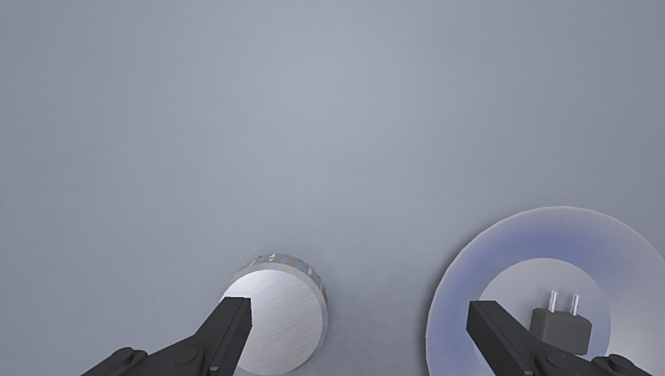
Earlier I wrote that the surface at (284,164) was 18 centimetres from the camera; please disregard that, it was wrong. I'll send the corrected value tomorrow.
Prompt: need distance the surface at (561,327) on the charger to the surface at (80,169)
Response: 40.9 centimetres

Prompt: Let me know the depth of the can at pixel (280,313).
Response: 20.8 centimetres or so.

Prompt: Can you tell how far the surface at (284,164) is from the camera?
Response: About 24 centimetres from the camera.

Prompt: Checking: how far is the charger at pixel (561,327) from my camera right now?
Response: Depth: 23 centimetres.

